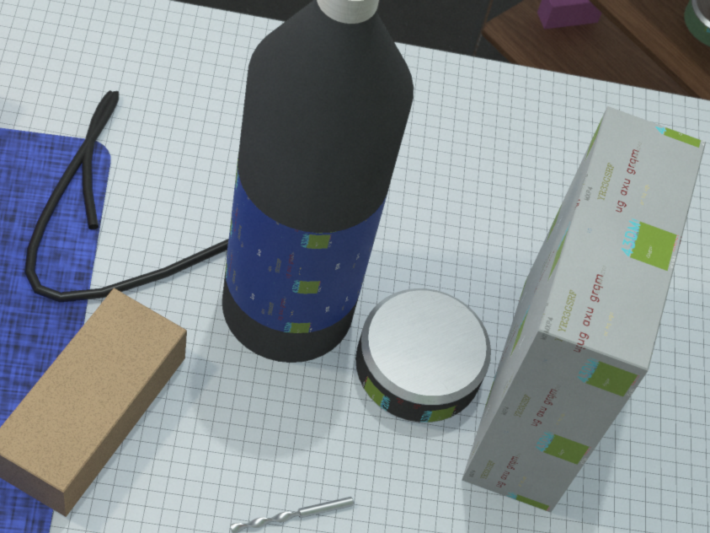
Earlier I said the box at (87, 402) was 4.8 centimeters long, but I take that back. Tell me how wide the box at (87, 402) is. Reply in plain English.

Approximately 6.1 centimeters.

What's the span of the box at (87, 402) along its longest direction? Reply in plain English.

13.3 centimeters, roughly.

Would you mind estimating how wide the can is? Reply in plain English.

About 8.3 centimeters across.

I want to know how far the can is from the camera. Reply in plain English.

Close to 89.7 centimeters.

